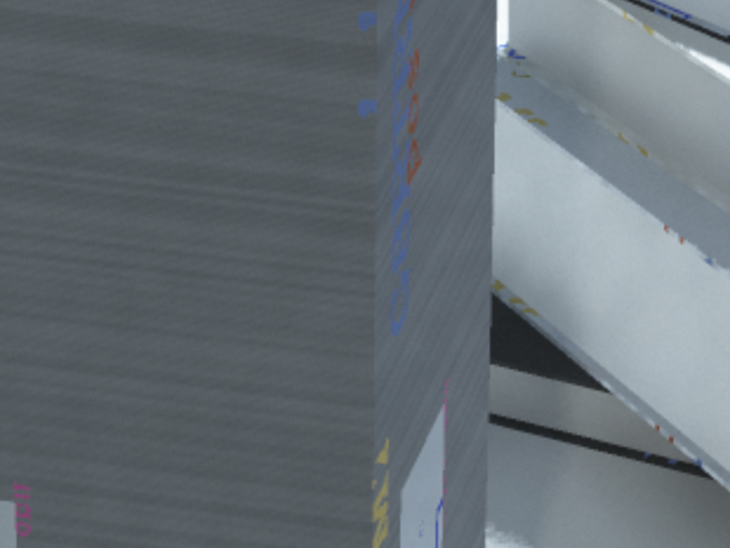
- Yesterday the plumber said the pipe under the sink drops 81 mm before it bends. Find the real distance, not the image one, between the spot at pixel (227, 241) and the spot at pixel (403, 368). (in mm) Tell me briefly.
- I'd say 30 mm.
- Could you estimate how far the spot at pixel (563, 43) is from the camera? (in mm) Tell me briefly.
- Roughly 580 mm from the viewpoint.
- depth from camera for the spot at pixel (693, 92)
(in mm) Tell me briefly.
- The depth is 548 mm.
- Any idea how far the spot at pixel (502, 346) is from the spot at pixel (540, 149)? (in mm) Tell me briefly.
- Approximately 31 mm.
